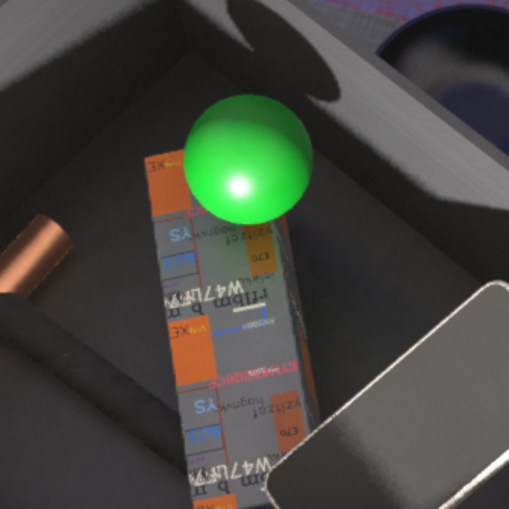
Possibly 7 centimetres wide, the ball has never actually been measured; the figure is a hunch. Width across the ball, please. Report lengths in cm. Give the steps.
Distance ≈ 123.7 cm
Edge pixels: (192, 187), (305, 130)
Size in pixels = √((305 − 192)² + (187 − 130)²) = 127 px
Focal length ≈ 2440 px
Physical size = distance × size in pixels / focal length = 123.7 × 127 / 2440 = 6.4 cm
